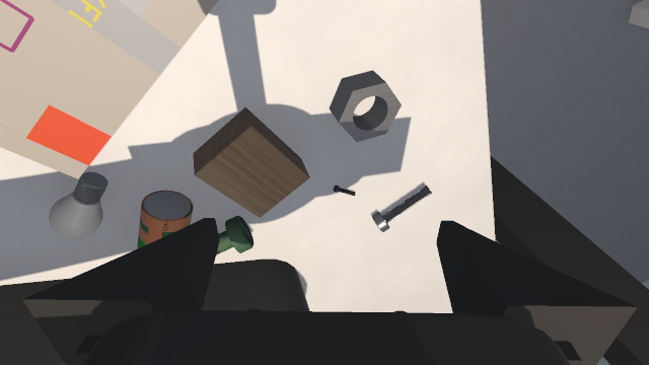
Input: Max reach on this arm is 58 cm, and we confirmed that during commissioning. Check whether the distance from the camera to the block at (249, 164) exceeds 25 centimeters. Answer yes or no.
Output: No.
